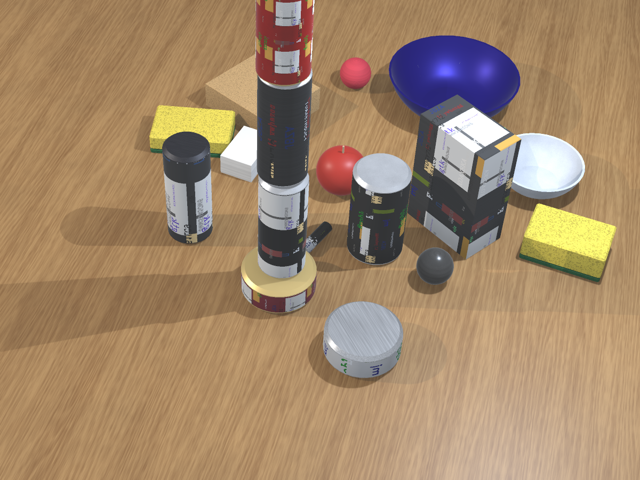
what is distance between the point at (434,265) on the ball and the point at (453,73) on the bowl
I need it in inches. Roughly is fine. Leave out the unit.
16

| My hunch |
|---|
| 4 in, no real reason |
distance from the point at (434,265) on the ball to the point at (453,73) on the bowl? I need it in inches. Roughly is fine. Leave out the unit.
16

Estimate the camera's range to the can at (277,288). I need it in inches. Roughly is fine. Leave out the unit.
50

